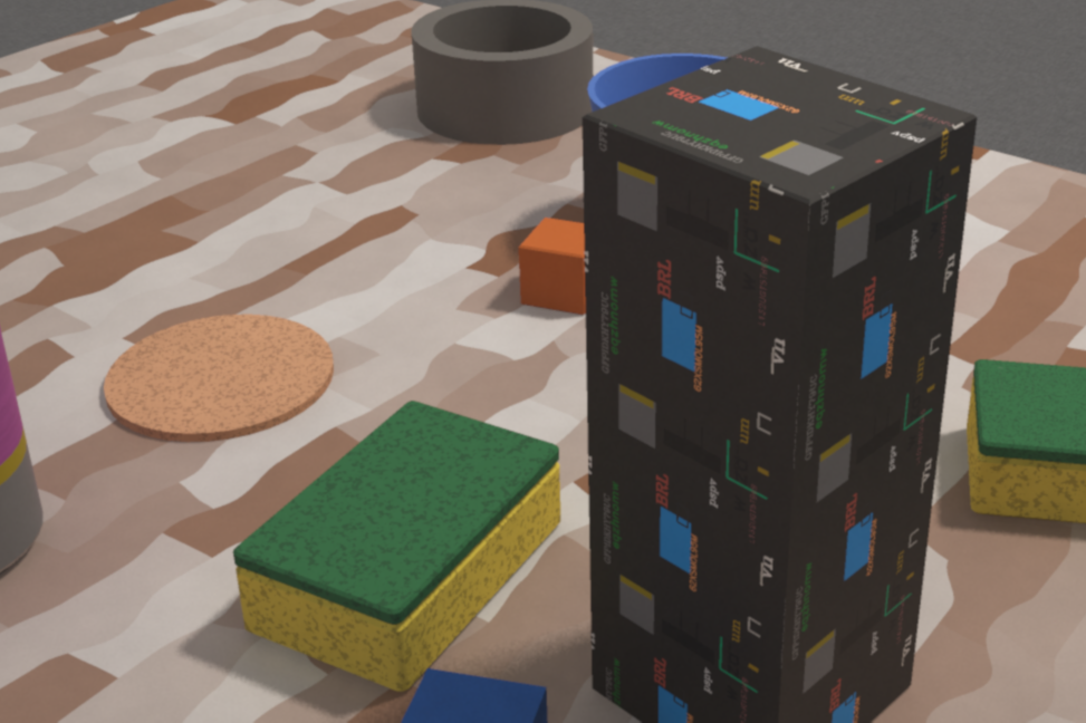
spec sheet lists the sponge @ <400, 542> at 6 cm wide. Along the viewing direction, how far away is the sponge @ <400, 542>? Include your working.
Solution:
Real size ≈ 6.0 cm, as given
Edge pixels: (327, 470), (480, 610)
Apparent size = √((480 − 327)² + (610 − 470)²) = 207 px
Focal length ≈ 1540 px
Depth = focal length × real size ÷ apparent size = 1540 × 6.0 ÷ 207 = 44.6 cm
